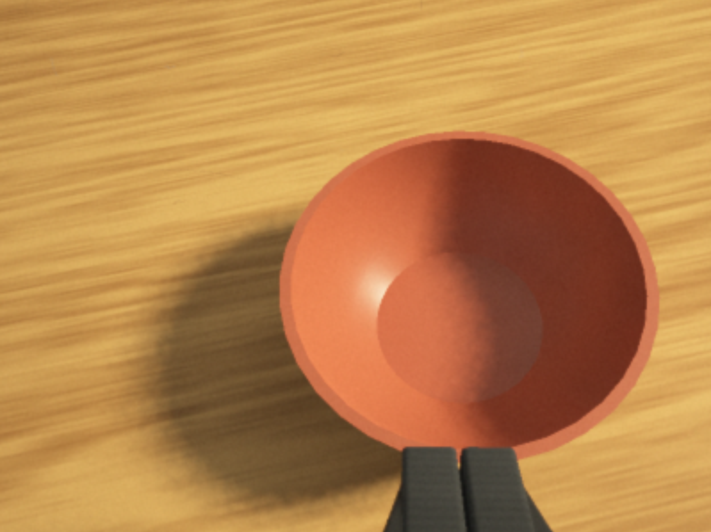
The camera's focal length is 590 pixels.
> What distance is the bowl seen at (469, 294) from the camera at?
Roughly 182 millimeters.
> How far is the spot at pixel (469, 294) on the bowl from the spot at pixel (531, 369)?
Close to 30 millimeters.
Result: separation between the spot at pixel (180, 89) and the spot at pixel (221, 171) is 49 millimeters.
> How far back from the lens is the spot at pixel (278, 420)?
The depth is 174 millimeters.
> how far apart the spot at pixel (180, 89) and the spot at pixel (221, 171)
It's 49 millimeters.
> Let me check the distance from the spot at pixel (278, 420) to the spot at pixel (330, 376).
It comes to 32 millimeters.
